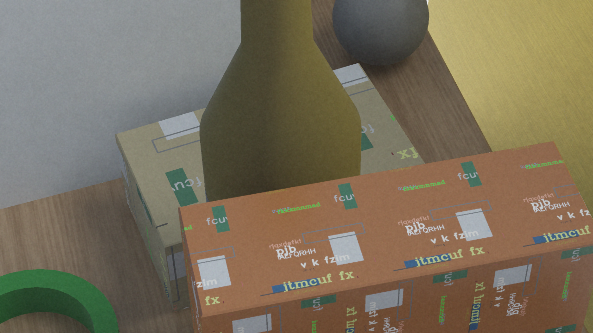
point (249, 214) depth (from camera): 21 inches
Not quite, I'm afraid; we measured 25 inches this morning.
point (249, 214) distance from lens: 25 inches
